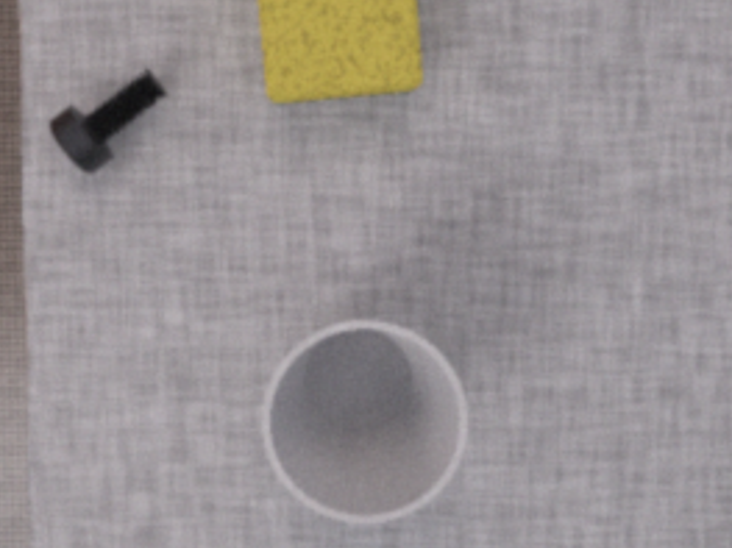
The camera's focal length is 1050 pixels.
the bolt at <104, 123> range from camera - 0.46 m
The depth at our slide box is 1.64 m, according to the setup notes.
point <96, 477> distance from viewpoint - 0.49 m
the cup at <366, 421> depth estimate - 0.49 m
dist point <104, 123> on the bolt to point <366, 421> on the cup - 0.18 m
